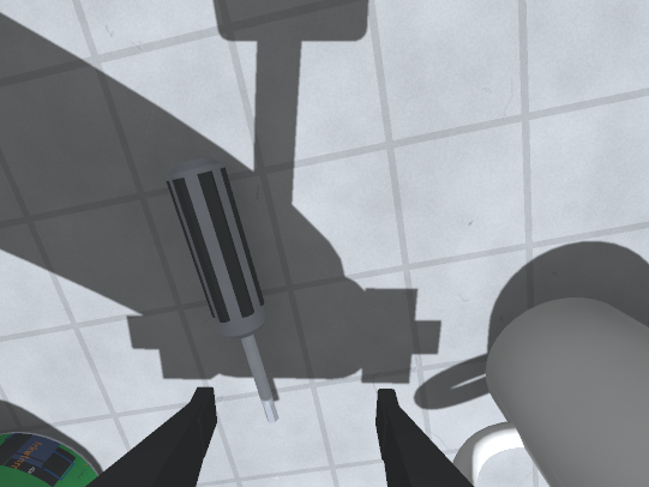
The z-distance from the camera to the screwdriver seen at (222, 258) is 0.139 meters.
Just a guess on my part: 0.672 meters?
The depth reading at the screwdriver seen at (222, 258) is 0.139 meters.
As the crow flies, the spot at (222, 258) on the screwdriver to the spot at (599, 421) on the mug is 0.132 meters.
